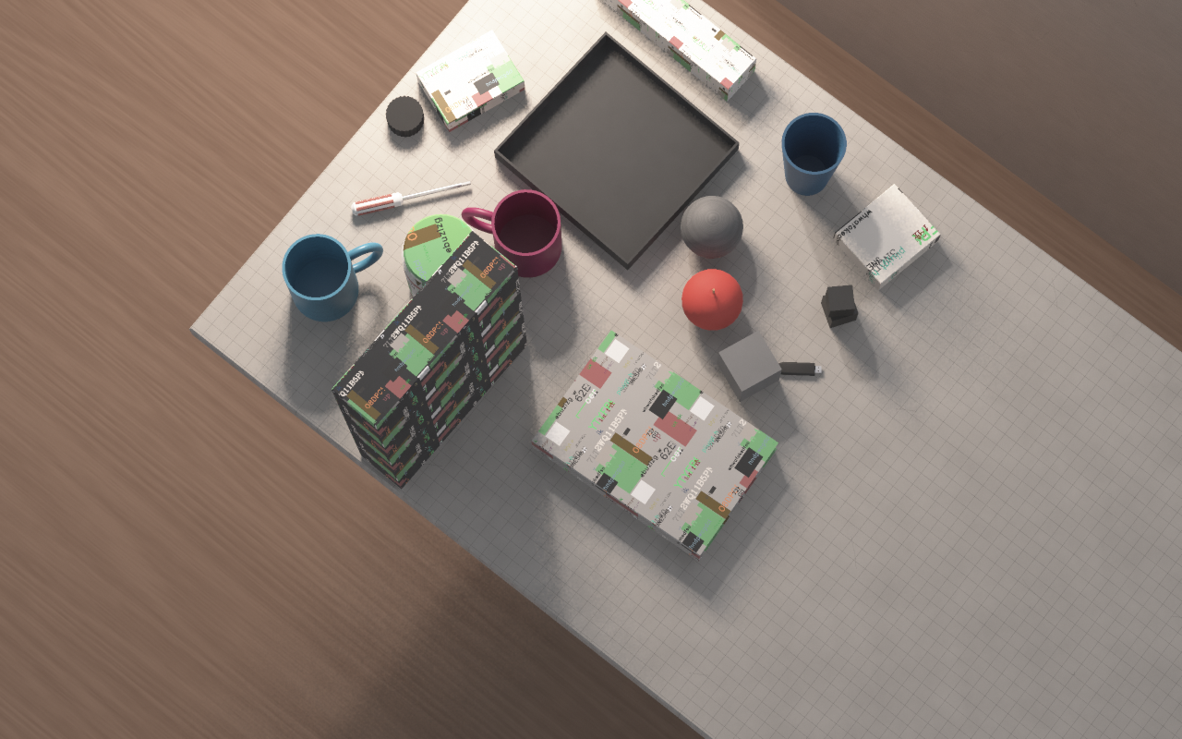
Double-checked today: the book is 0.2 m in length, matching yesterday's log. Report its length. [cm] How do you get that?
Physical size ≈ 20.0 cm (from the question)
There's nothing to calculate: the length is 20.0 cm.
